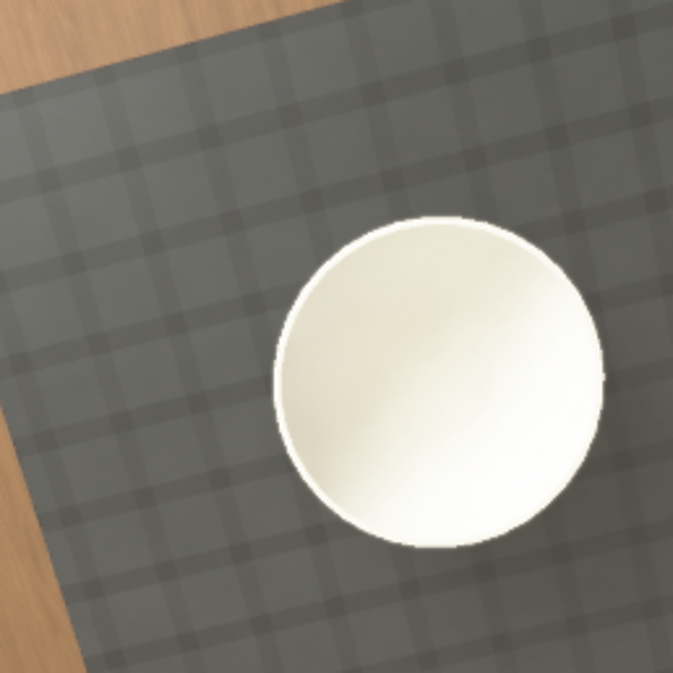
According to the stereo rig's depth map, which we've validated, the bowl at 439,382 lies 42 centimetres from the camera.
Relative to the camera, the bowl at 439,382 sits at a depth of 42 centimetres.
